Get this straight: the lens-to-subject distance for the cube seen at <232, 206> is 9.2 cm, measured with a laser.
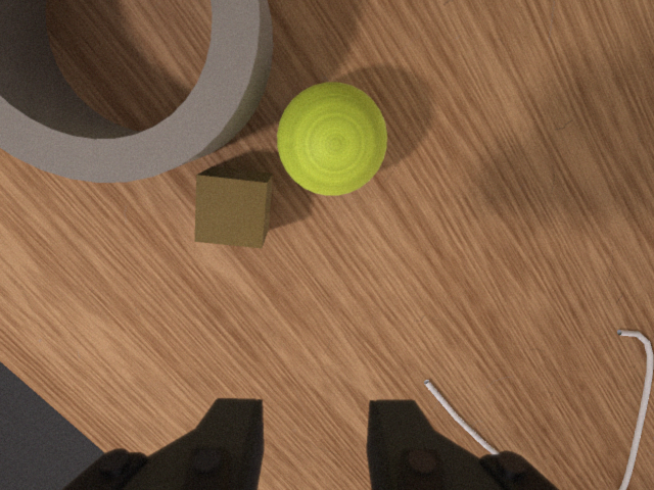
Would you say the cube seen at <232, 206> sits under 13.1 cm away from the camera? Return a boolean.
True
